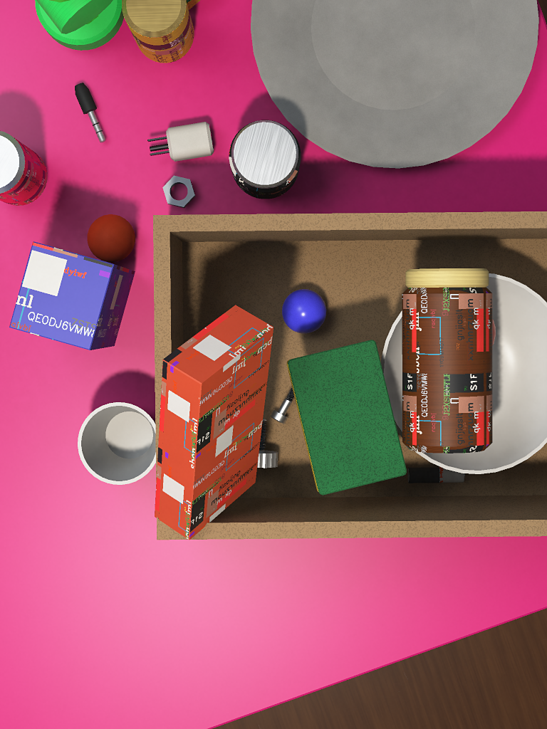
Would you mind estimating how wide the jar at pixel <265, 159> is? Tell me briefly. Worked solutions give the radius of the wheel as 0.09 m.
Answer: The jar at pixel <265, 159> measures 0.06 m across.
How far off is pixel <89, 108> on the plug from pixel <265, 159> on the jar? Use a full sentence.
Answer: The Euclidean distance from pixel <265, 159> on the jar to pixel <89, 108> on the plug measures 0.19 m.
